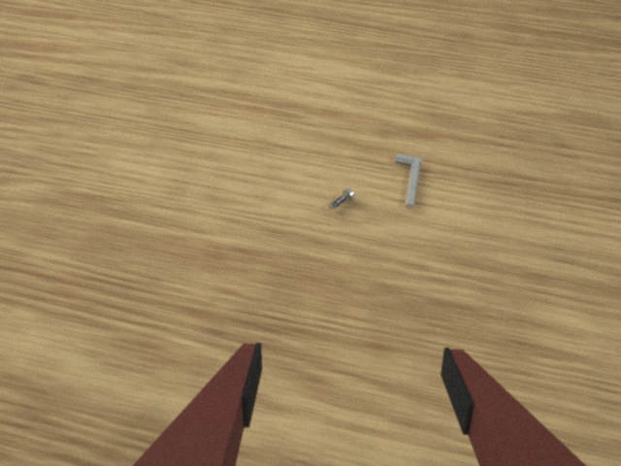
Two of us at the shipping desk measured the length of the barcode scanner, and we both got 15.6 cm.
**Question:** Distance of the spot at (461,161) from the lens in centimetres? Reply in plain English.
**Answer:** It's about 39.1 centimetres away.

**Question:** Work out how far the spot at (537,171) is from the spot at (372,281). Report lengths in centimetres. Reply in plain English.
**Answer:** They're about 19.7 centimetres apart.

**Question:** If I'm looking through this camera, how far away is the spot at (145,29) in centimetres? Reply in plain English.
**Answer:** About 49.6 centimetres.

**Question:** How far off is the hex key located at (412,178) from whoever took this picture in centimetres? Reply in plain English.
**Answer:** 36.8 centimetres, roughly.

